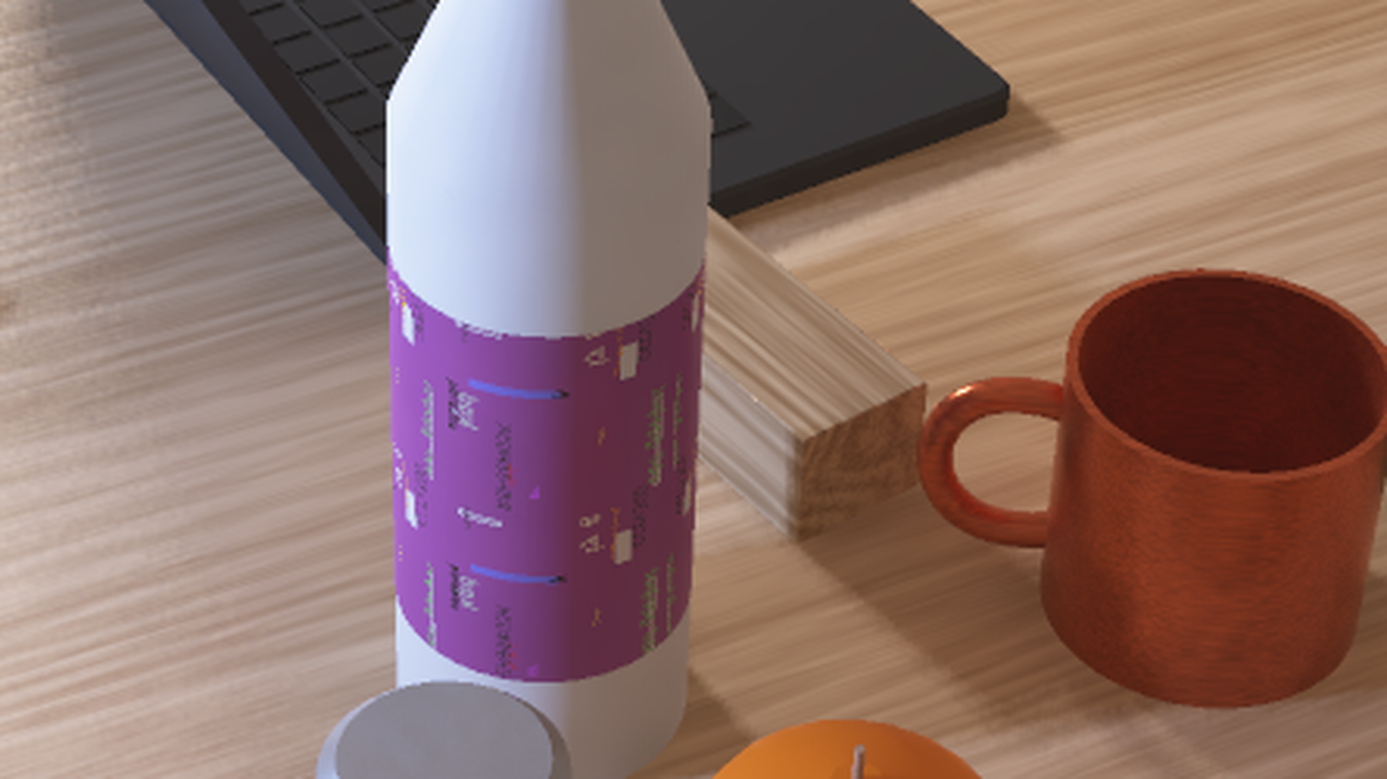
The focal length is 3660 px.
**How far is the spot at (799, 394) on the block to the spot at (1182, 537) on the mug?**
roughly 4.9 inches

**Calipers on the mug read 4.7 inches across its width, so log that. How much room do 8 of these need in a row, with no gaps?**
37.6 inches

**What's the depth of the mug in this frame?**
roughly 36.4 inches

